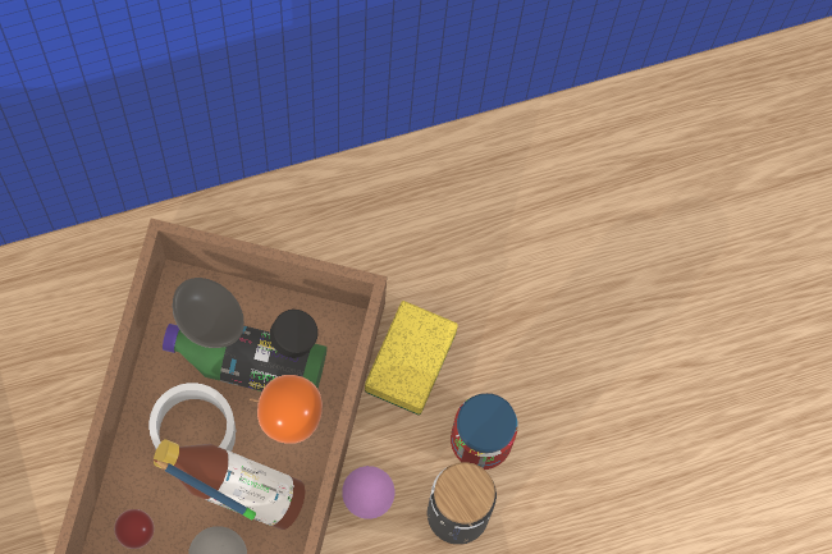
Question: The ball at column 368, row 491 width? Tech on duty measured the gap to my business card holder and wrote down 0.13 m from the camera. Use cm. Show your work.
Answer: Distance ≈ 252.0 cm
Endpoints: (342, 492), (393, 492)
Span in pixels = 393 − 342 = 51 px
Focal length ≈ 2360 px
True span = distance × span in pixels ÷ focal length = 252.0 × 51 ÷ 2360 = 5.4 cm
